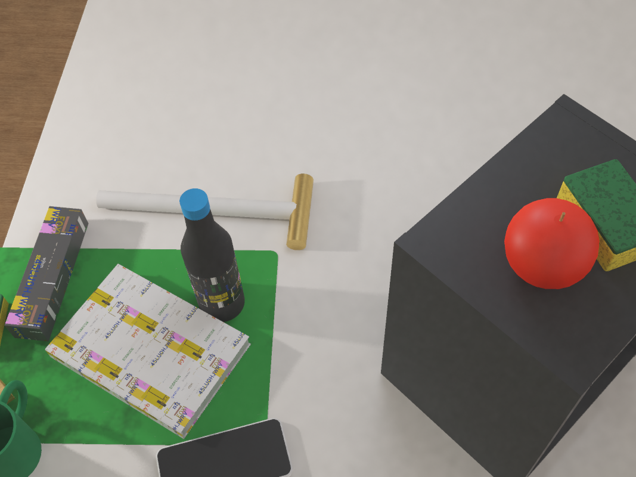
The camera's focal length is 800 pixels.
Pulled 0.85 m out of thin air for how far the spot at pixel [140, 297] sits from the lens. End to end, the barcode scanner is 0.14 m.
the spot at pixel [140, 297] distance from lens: 1.02 m.
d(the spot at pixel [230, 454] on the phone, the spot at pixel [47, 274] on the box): 0.33 m.
